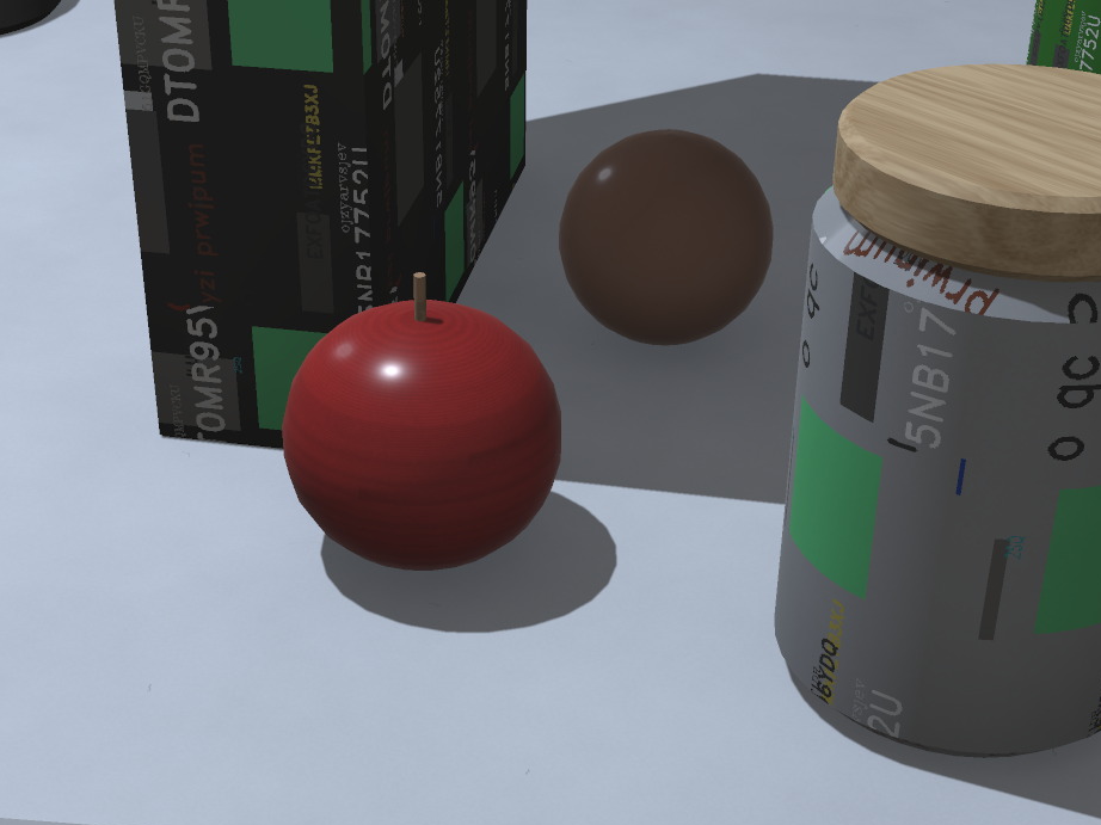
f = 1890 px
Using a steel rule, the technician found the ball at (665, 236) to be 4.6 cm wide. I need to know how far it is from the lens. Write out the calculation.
True span = 4.6 cm (as stated)
Endpoints: (590, 313), (742, 161)
Span in the image = √((742 − 590)² + (313 − 161)²) = 215 px
Depth = focal length × true span ÷ span in the image = 1890 × 4.6 ÷ 215 = 40.4 cm
